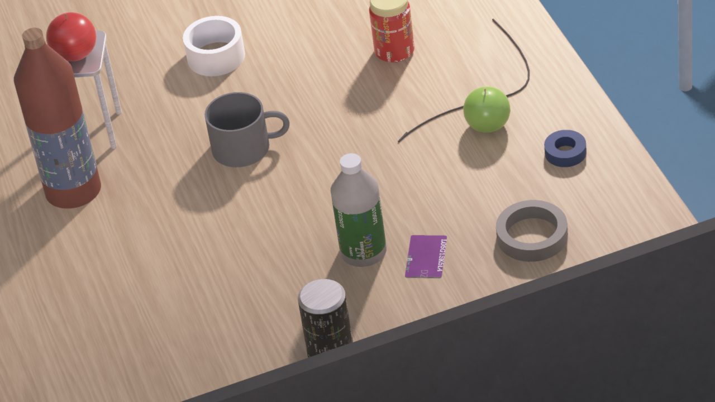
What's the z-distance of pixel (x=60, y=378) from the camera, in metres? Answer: Depth: 3.2 meters.
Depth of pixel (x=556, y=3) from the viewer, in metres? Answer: The depth is 5 meters.
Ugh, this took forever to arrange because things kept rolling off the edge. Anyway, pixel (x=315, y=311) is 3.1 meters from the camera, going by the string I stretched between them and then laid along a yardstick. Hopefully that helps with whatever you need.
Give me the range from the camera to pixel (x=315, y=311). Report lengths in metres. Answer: The stated value is 3.1 meters.
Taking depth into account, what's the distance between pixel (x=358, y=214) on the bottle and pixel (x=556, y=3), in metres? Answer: I get 1.8 meters.
